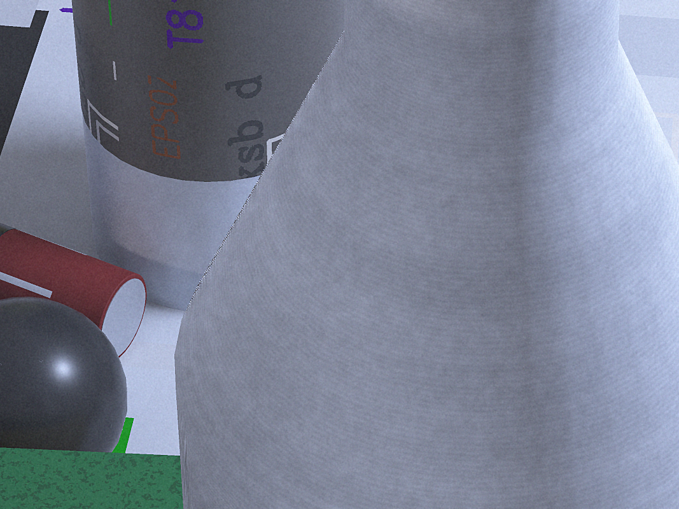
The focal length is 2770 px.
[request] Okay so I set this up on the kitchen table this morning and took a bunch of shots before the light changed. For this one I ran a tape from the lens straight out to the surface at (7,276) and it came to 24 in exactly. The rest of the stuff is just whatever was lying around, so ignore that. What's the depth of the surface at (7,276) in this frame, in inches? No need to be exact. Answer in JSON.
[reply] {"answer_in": 24}
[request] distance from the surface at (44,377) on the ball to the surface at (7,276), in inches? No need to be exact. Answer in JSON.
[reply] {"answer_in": 2}
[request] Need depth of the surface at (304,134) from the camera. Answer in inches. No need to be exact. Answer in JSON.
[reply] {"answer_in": 13}
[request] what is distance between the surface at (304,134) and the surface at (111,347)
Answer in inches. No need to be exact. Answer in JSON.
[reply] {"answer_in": 10}
